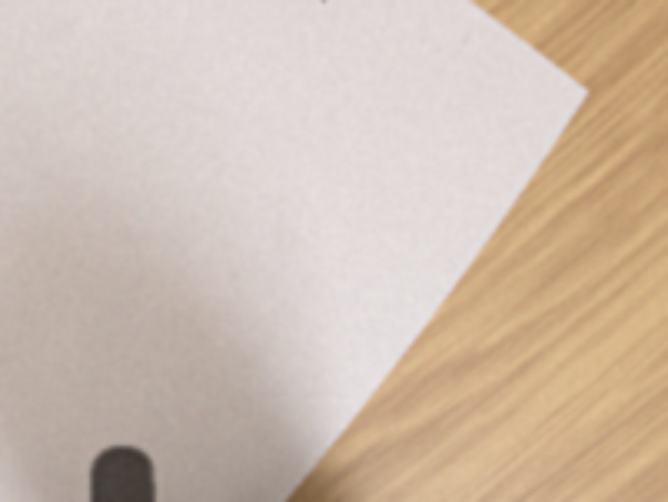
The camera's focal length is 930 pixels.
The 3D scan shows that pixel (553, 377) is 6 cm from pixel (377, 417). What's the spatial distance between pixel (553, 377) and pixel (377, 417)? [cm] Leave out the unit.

6

